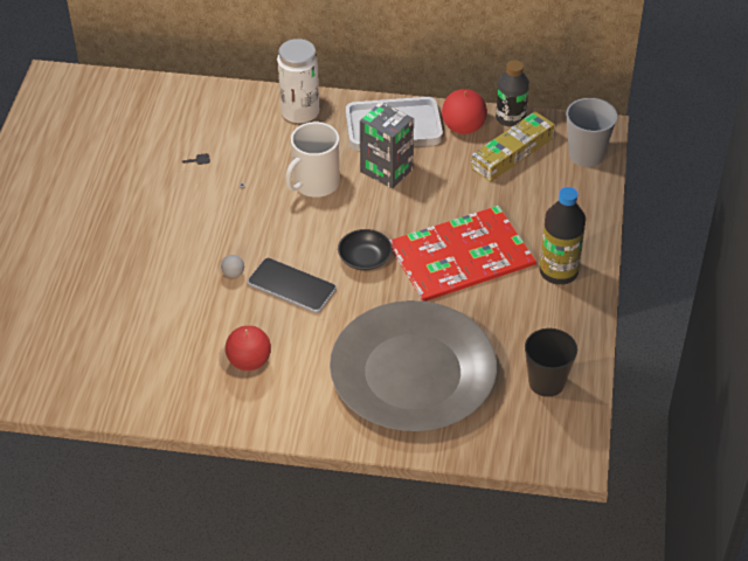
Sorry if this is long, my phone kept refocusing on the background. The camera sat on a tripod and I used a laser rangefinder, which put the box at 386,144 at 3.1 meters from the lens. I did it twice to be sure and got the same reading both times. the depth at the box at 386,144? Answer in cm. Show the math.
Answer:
Depth = 310.0 cm (from the question)
Answer: 310.0 cm
